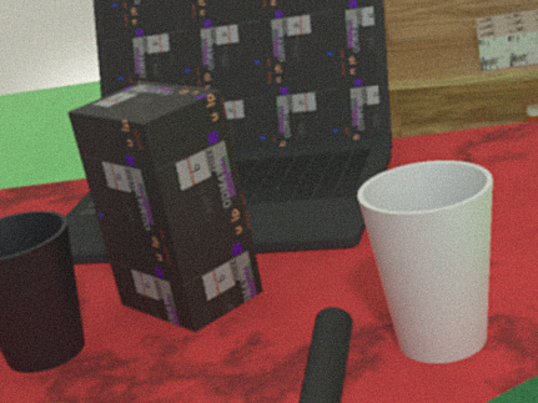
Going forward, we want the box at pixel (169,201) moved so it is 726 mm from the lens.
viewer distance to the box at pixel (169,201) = 688 mm
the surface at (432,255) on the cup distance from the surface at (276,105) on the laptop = 446 mm
